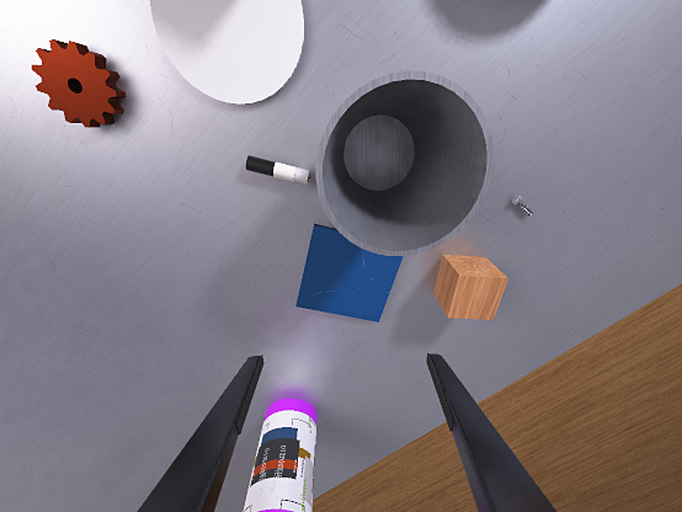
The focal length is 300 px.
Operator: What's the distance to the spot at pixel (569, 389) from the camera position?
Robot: Approx. 124.7 cm.
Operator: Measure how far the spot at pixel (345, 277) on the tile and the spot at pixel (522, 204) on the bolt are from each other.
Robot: Approx. 15.4 cm.
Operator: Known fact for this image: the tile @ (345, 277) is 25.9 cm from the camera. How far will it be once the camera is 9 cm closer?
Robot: 16.9 cm.
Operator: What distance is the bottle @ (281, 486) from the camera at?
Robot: Approx. 24.5 cm.
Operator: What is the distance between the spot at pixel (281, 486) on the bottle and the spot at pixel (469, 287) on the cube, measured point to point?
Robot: Approx. 22.3 cm.
